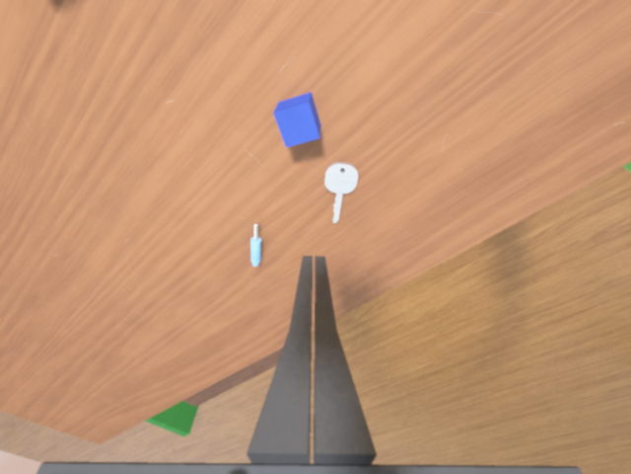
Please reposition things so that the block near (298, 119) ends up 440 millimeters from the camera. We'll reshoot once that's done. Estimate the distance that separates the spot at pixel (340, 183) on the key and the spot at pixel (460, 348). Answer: 1708 millimeters
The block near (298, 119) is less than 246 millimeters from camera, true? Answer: Yes
